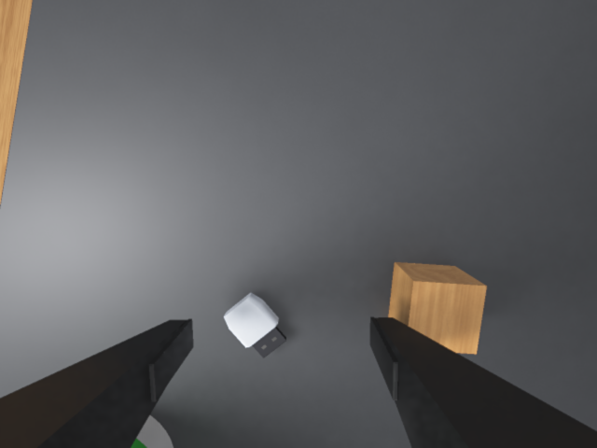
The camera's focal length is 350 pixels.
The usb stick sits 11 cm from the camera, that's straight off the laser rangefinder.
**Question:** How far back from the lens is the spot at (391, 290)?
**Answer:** 16.2 cm

